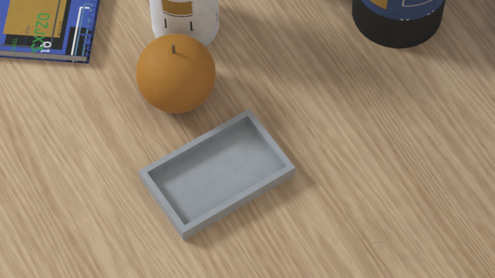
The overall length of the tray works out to 10.5 cm.
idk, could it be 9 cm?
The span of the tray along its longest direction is 10.5 cm.
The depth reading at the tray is 102.8 cm.
